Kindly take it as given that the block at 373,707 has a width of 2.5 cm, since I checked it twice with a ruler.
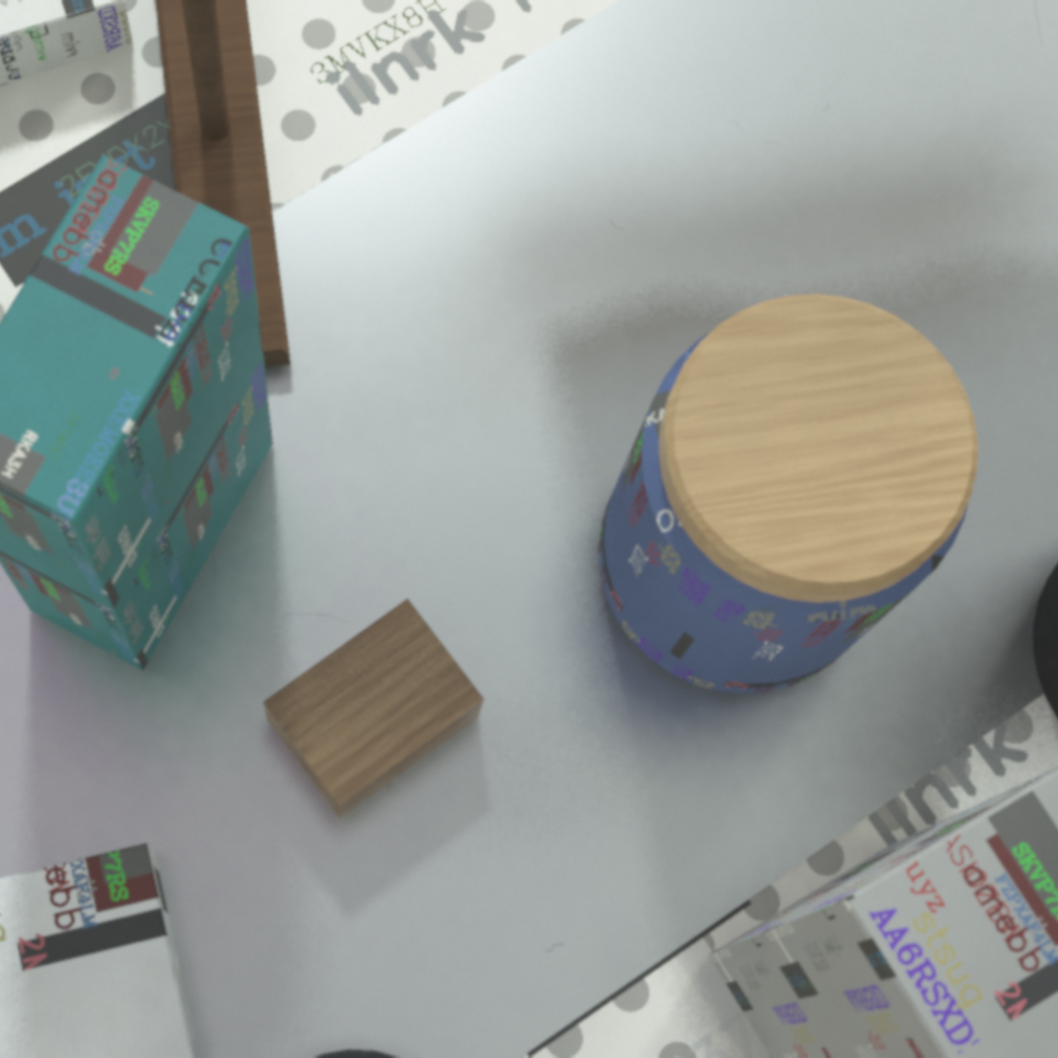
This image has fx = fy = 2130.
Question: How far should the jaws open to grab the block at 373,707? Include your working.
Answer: Real size ~ 2.5 cm (as stated)
So the width is 2.5 cm.
